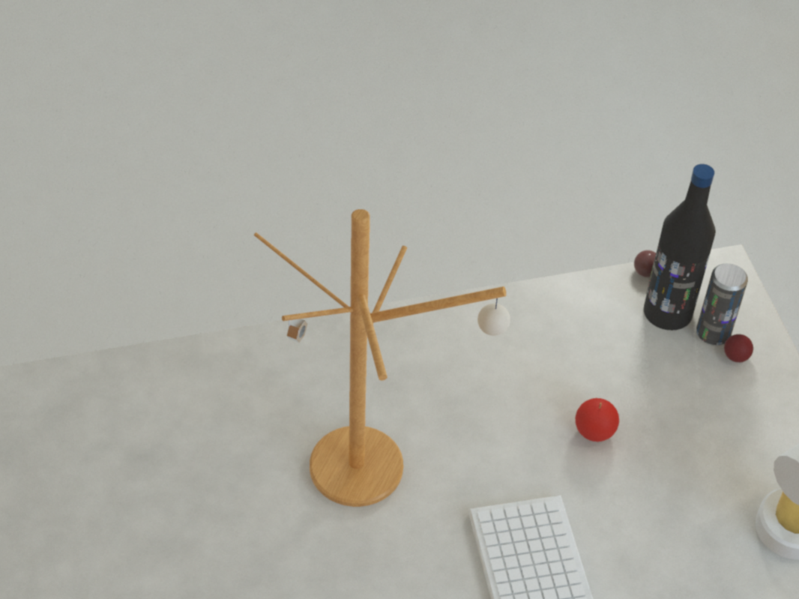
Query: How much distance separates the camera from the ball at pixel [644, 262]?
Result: 7.8 feet.
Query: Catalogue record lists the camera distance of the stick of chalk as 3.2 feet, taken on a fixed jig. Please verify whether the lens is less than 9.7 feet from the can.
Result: Yes.
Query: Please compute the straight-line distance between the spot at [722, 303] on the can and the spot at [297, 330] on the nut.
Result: 2.4 feet.
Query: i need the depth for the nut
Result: 6 feet.
